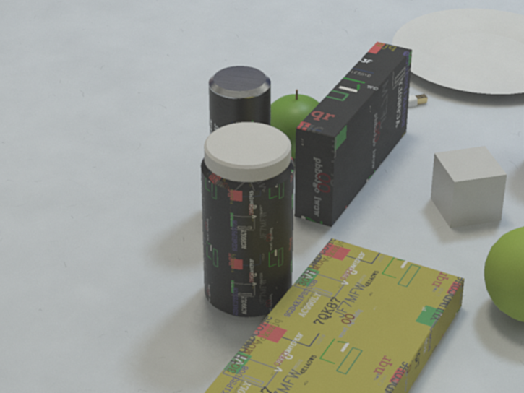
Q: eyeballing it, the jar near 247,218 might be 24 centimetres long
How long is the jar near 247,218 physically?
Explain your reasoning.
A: Distance from the camera: about 99.3 cm
Edges: (247, 122), (247, 316)
Apparent size = 316 - 122 = 194 px
Focal length: about 1270 px
Actual size = distance from the camera * apparent size / focal length = 99.3 * 194 / 1270 = 15.2 cm
